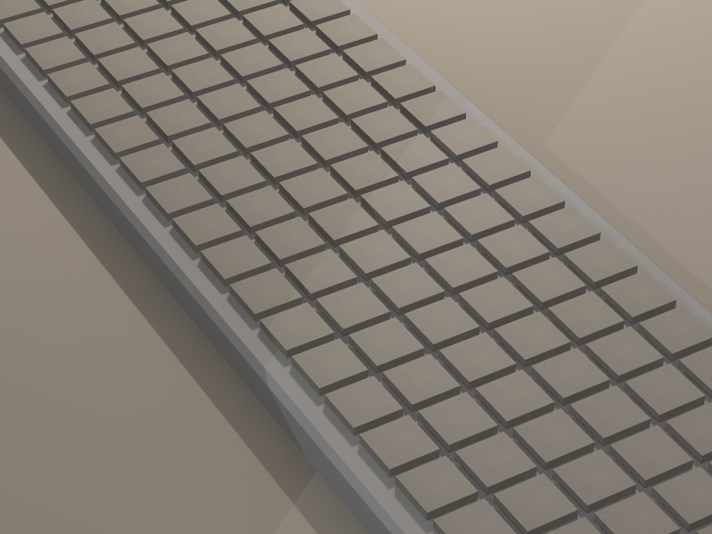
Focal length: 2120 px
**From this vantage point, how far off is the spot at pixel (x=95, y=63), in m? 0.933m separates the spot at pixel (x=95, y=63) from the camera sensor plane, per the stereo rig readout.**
0.933

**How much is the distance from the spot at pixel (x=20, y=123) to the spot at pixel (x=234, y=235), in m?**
0.147

